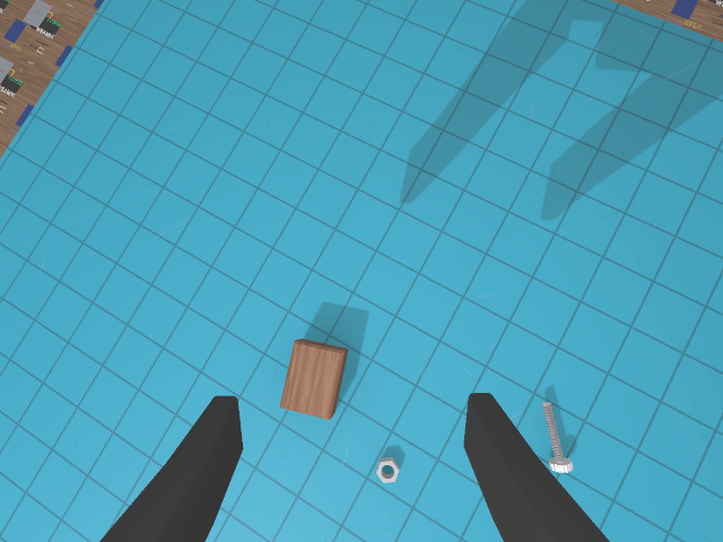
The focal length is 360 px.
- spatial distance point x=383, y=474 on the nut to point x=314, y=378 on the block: 5.9 cm
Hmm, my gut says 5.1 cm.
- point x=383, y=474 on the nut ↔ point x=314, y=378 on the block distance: 5.9 cm
